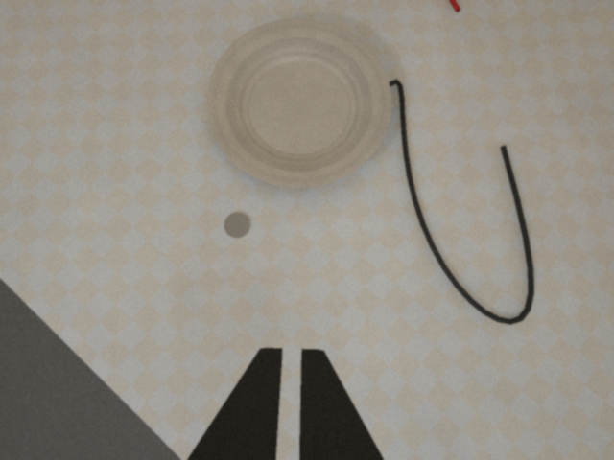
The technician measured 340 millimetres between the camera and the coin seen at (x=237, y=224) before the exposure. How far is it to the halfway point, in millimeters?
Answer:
170
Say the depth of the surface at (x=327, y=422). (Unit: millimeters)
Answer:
105
